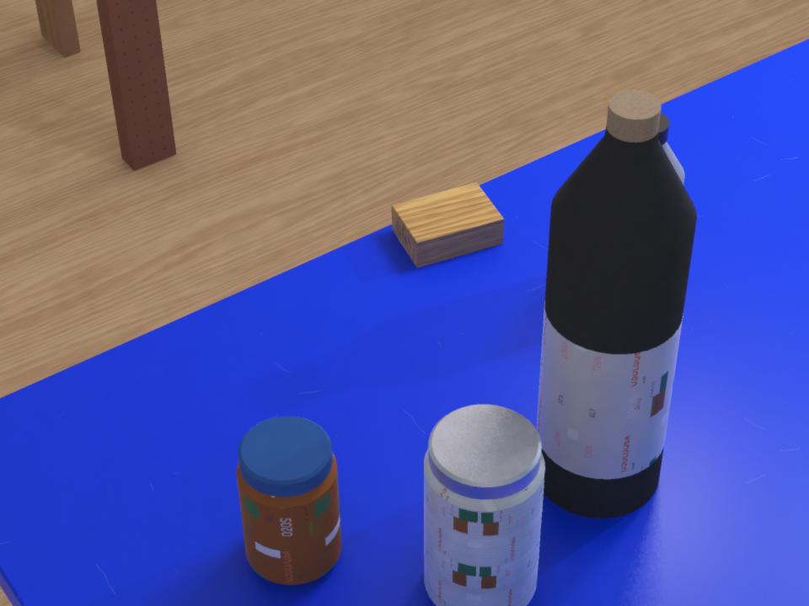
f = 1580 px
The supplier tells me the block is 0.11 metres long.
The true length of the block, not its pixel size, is 0.11 metres.
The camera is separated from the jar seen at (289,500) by 1.29 metres.
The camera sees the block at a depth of 1.68 metres.
